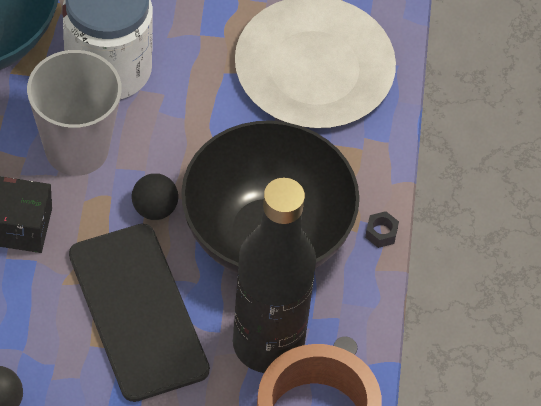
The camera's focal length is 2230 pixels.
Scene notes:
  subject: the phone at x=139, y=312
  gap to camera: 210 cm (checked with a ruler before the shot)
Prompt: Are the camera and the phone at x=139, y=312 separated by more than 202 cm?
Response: Yes

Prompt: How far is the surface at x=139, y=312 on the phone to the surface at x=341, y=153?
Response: 25 cm

